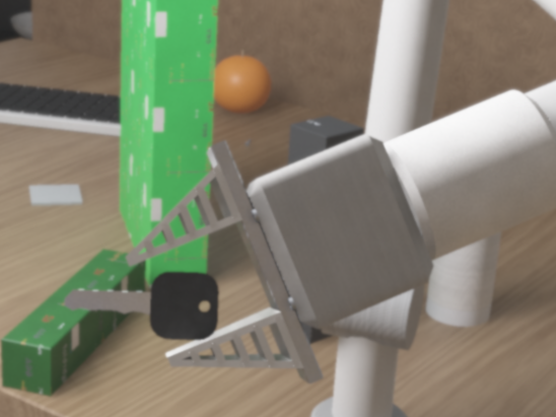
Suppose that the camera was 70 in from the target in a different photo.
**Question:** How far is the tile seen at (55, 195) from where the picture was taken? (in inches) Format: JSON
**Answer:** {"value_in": 53}

